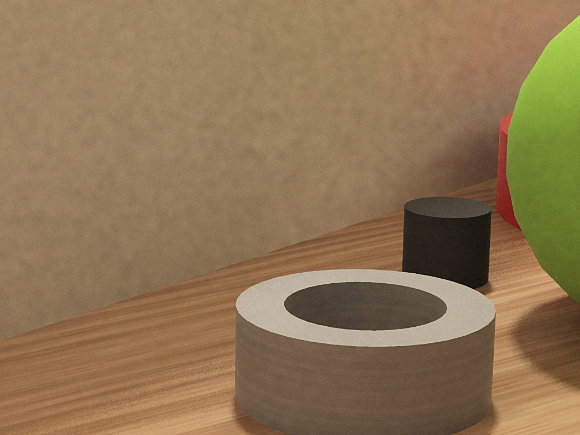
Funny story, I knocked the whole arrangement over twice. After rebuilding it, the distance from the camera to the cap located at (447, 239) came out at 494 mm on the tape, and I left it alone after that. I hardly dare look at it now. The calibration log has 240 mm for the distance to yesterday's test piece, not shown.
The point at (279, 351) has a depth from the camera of 386 mm.
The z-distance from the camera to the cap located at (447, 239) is 494 mm.
